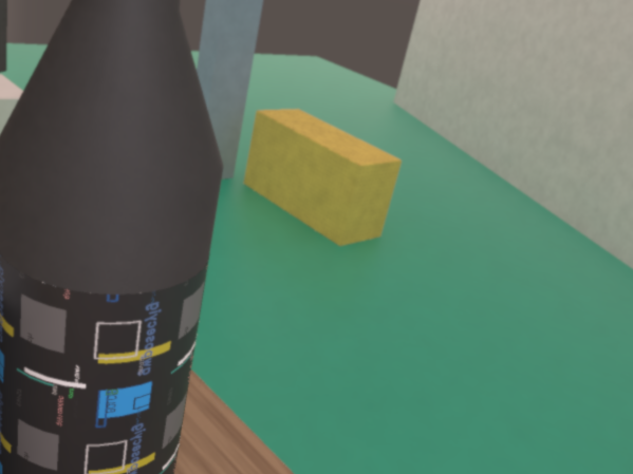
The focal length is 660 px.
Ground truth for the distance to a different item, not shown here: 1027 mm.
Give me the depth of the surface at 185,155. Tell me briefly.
Around 212 mm.
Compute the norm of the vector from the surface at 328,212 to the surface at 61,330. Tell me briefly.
My estimate is 2423 mm.
